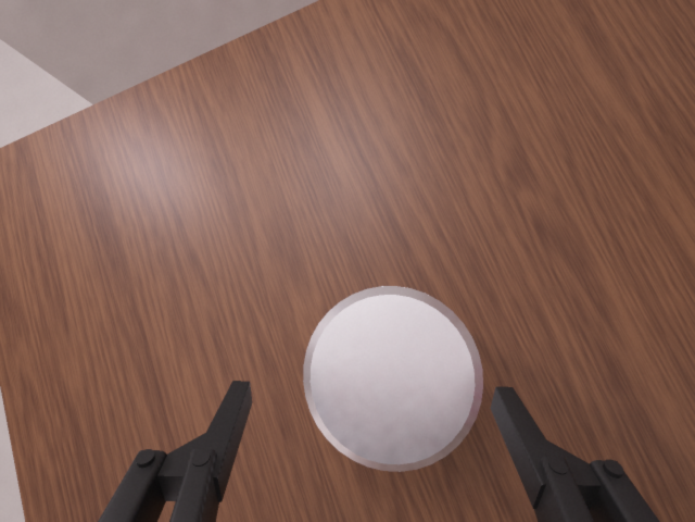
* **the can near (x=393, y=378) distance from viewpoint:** 15.1 cm
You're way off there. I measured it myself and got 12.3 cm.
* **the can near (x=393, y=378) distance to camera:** 12.3 cm
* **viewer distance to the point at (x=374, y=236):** 22.3 cm
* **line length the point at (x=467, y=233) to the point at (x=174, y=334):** 18.5 cm
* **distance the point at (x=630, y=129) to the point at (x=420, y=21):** 14.1 cm
